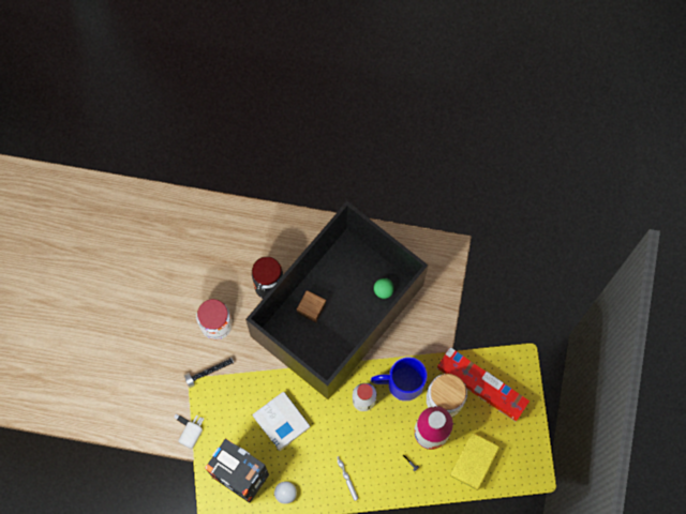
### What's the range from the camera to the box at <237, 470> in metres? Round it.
2.7 meters

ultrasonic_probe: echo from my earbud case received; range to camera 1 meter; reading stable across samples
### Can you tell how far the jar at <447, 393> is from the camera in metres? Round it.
2.8 meters

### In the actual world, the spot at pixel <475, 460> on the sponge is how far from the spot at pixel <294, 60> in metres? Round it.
1.5 meters

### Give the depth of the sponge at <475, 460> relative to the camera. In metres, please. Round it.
2.9 meters

